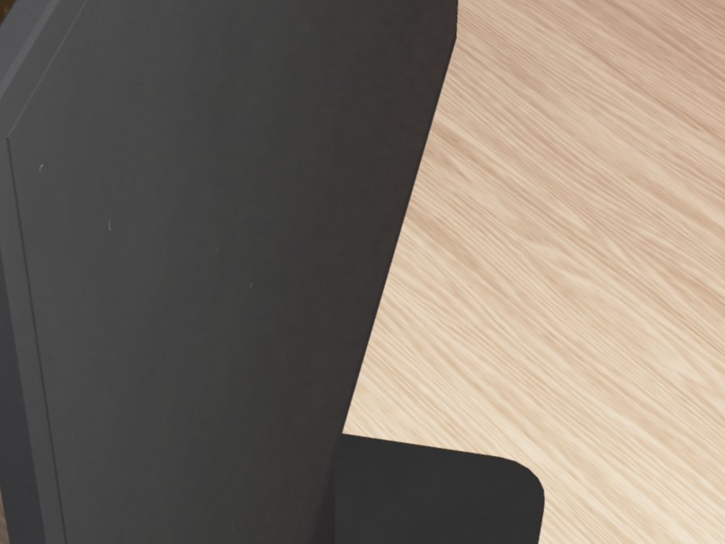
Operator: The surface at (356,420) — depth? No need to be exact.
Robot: ~94 cm
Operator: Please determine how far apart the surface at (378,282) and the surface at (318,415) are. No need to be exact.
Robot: ~13 cm
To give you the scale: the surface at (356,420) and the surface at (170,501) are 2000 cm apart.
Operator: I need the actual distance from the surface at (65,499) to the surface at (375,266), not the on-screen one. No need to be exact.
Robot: ~42 cm
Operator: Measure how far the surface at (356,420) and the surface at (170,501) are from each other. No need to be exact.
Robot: That 2000 cm doesn't fit this picture. I'd estimate 47 cm.
